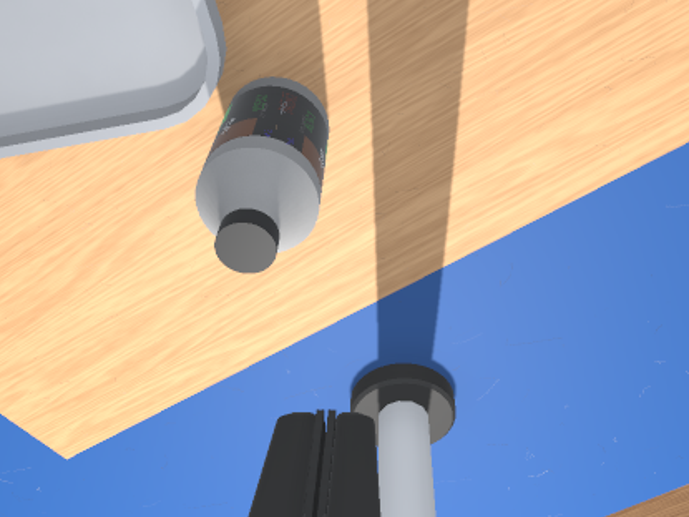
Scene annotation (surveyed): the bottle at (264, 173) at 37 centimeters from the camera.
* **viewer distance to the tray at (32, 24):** 44.2 centimeters
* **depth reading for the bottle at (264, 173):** 37 centimeters
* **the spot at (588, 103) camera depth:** 45.7 centimeters
